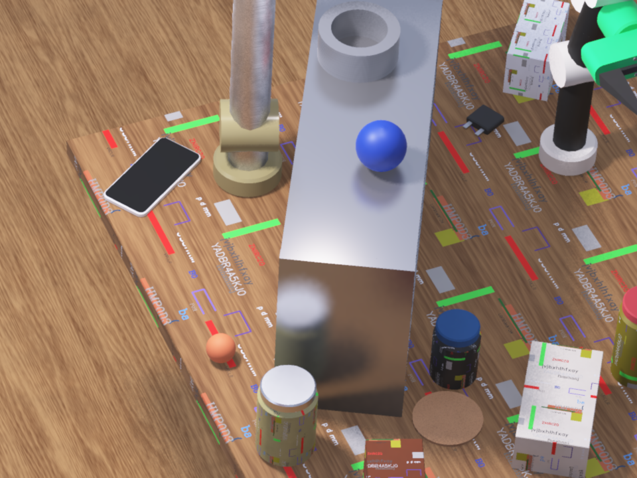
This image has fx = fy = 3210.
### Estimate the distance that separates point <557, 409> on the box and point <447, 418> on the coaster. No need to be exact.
about 15 centimetres

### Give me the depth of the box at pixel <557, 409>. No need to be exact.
about 417 centimetres

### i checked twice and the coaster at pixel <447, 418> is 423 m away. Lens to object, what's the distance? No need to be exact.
About 423 centimetres, going by the photo. Is 423 m a typo?

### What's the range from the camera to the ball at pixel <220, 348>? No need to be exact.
about 426 centimetres

